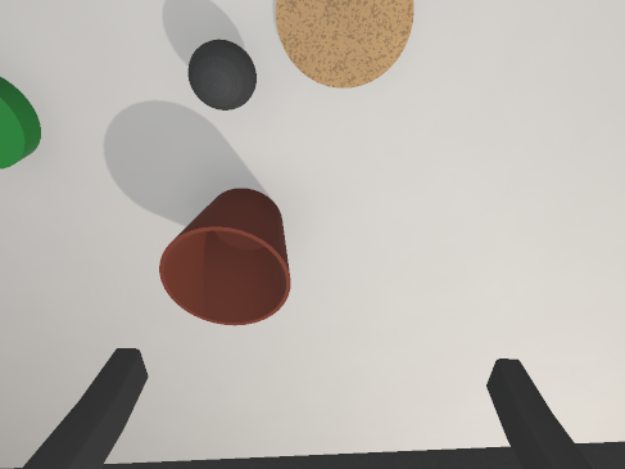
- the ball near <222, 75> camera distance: 9.1 inches
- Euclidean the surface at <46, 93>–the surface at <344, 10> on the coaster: 8.6 inches
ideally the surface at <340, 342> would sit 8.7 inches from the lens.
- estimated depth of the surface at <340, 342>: 16.8 inches
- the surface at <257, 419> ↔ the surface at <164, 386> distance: 5 inches
